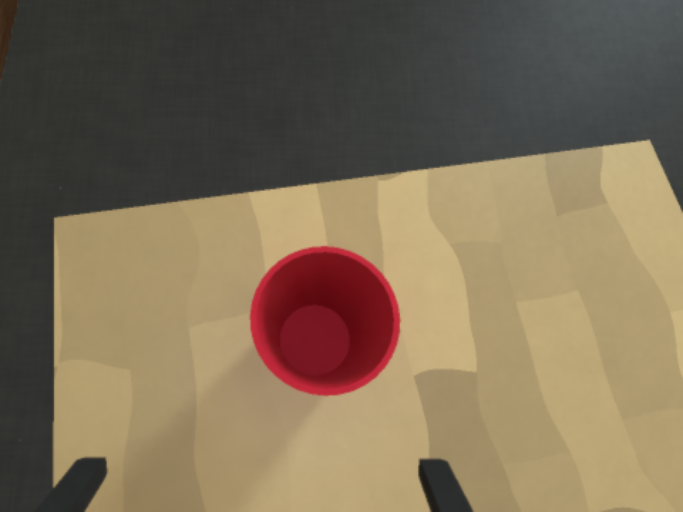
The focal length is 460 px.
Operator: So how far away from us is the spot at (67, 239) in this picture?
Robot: 28.6 centimeters
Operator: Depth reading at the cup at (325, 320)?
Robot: 28.7 centimeters
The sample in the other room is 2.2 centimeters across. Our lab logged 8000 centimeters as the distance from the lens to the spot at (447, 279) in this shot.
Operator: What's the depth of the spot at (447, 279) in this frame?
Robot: Roughly 31 centimeters. The 8000 centimeters figure must have the wrong number or unit.
